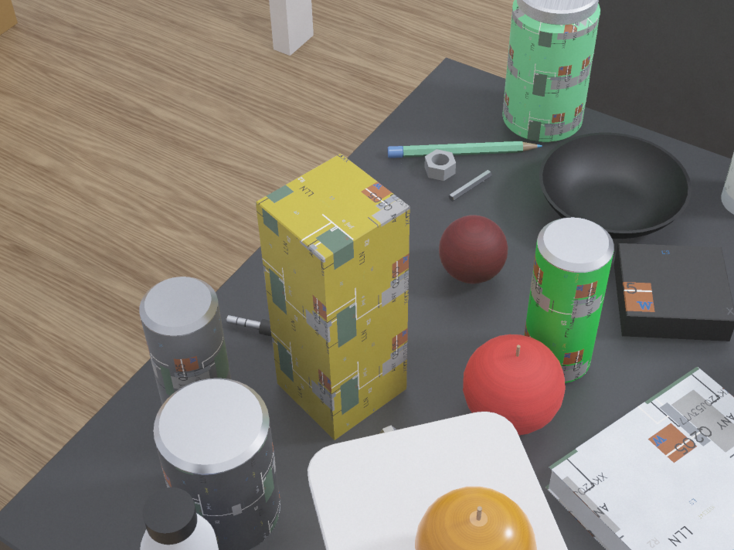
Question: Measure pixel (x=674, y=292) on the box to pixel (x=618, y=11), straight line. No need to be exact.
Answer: ~48 centimetres

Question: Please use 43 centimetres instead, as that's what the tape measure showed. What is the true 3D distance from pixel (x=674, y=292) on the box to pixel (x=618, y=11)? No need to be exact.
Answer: 43 centimetres

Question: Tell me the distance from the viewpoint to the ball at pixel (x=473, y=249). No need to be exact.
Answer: ~79 centimetres

